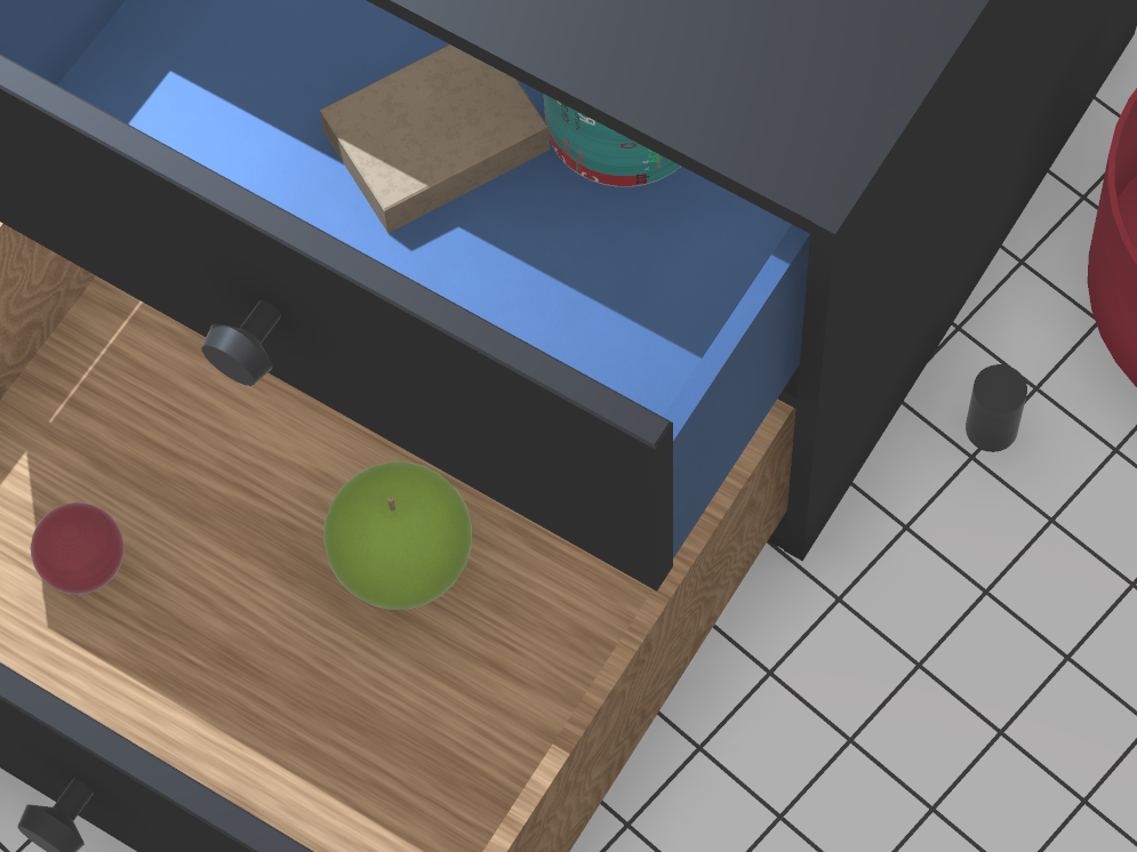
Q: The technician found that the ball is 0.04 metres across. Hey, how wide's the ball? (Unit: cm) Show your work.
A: True size = 4.0 cm (as stated)
So the width is 4.0 cm.
